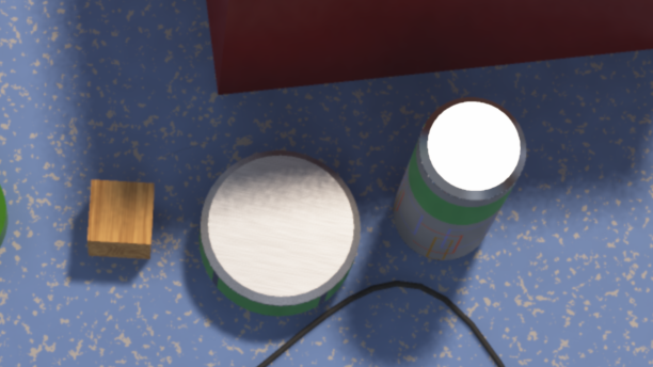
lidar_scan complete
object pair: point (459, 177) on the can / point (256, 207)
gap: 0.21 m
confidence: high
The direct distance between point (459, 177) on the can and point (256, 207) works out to 0.21 m.
